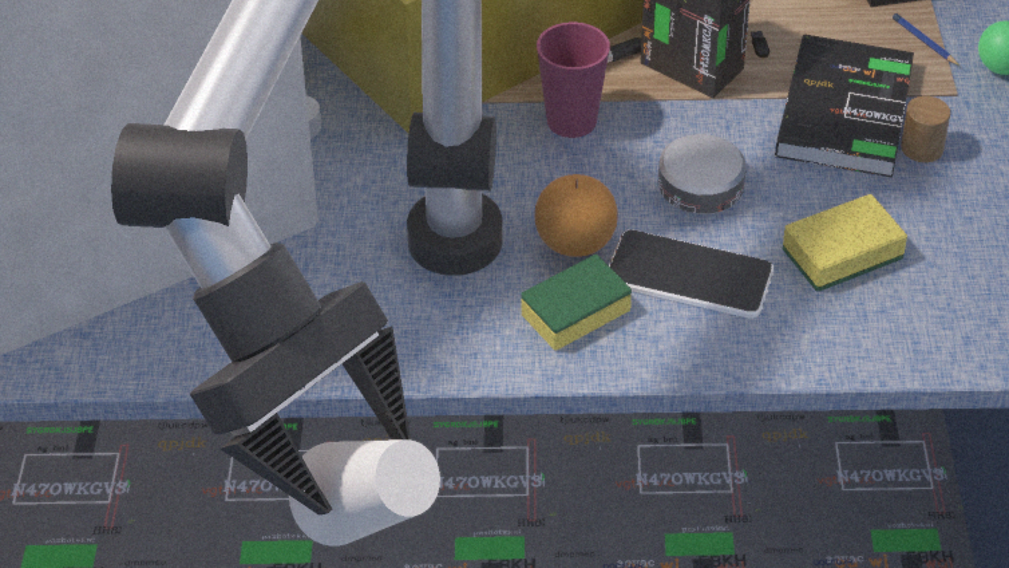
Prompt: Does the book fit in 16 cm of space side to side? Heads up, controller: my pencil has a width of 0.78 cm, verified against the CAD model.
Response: yes

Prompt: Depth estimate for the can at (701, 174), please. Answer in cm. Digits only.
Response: 189

